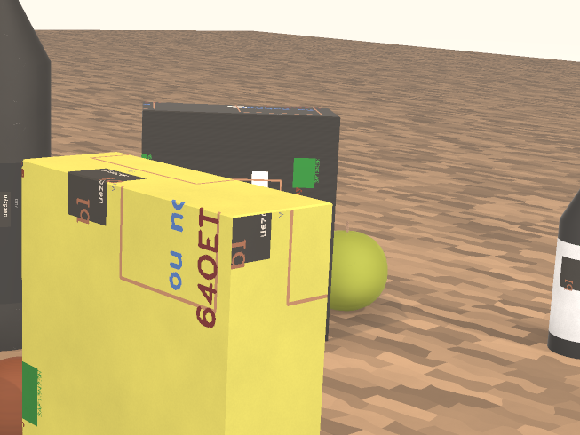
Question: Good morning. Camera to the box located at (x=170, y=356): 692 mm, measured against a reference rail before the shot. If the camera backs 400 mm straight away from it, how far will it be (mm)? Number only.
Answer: 1092

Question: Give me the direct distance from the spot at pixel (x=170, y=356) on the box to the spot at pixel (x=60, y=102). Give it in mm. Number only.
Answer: 2912

